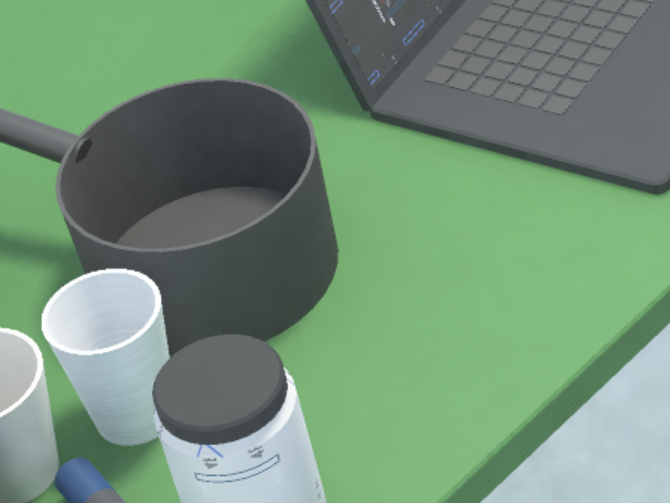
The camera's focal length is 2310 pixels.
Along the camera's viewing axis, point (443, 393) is 1.41 m out.
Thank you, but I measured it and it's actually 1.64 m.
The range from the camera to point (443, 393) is 1.64 m.
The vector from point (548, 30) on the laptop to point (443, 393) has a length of 0.4 m.
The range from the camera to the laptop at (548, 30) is 1.91 m.
